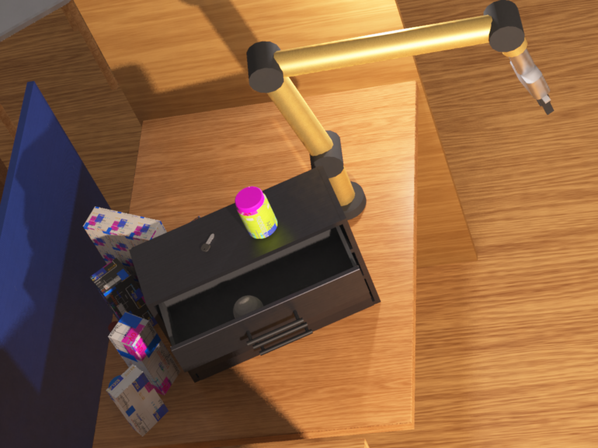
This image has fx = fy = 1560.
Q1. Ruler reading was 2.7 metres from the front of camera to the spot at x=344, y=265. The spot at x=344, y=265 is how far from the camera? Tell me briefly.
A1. You said it's 2.7 metres.

